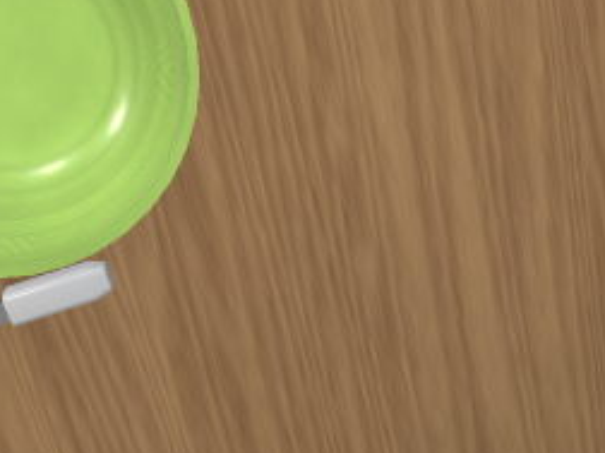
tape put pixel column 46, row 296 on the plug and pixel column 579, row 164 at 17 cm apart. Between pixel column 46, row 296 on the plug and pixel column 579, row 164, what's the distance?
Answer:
17 cm
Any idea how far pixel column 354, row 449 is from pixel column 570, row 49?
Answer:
14.9 cm
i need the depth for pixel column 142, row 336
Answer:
24.1 cm
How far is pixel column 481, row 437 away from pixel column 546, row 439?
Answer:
2.3 cm
